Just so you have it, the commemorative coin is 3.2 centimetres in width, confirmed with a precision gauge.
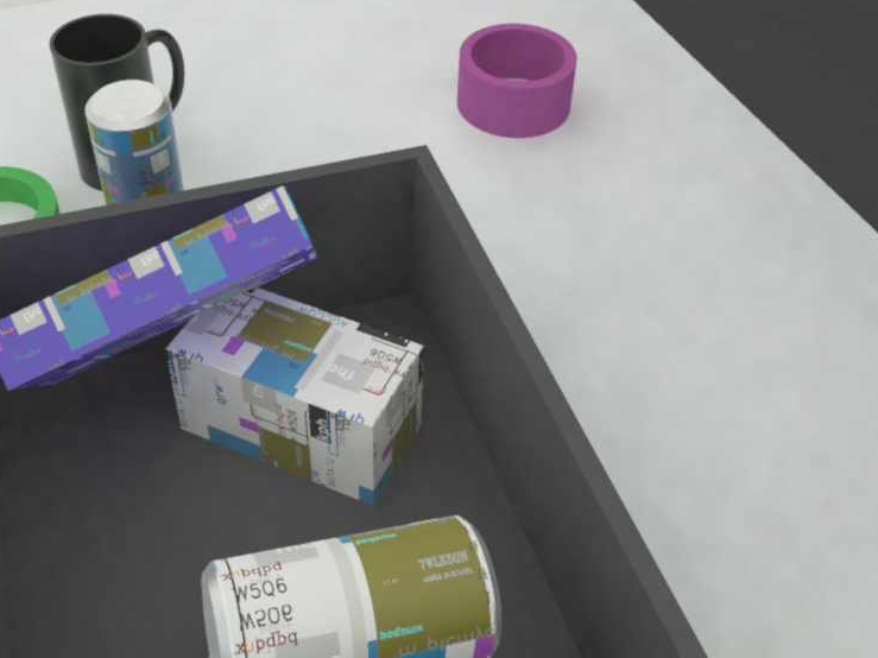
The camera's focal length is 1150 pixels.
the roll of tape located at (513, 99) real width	9.1 centimetres
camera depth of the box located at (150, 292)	59.3 centimetres
